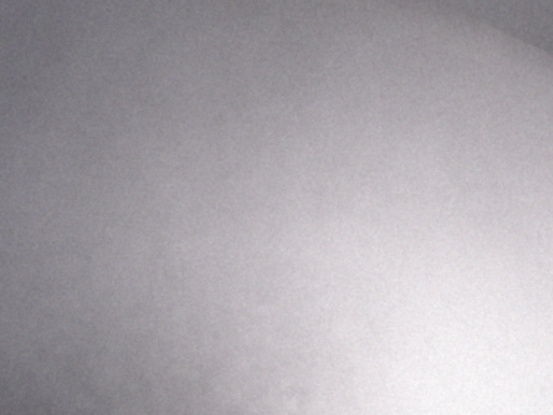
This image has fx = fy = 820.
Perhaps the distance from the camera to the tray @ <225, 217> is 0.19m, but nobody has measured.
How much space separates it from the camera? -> 0.239m
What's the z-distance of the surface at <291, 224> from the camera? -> 0.239m
